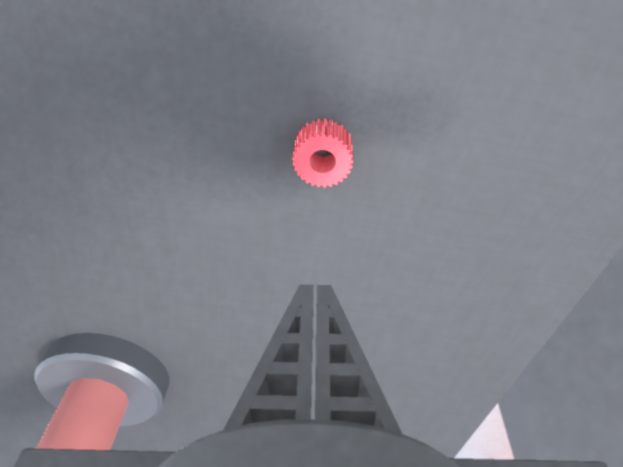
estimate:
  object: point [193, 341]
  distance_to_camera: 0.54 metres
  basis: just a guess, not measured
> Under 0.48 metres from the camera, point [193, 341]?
Yes
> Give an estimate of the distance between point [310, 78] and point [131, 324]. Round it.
Roughly 0.21 metres
